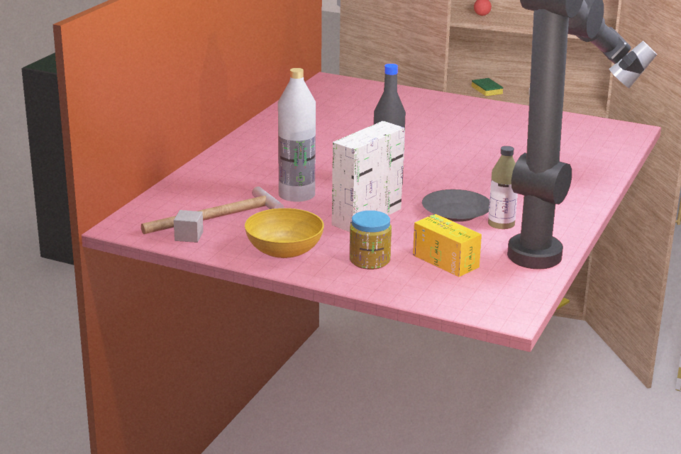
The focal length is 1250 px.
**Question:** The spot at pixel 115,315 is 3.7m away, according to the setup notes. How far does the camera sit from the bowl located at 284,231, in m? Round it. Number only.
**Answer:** 3.4

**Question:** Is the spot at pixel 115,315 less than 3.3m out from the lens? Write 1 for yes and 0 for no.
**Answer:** 0

